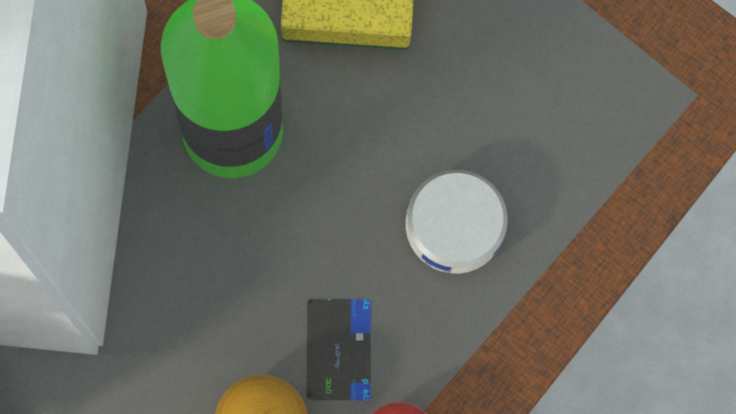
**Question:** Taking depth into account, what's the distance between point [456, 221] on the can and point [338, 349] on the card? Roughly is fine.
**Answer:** roughly 15 cm

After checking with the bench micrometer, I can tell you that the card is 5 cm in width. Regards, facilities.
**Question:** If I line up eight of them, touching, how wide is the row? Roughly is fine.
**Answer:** 40 cm

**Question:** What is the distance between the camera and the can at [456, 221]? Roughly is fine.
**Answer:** roughly 141 cm

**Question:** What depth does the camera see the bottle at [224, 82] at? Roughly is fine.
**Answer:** roughly 122 cm

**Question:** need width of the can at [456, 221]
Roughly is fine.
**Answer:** roughly 8 cm

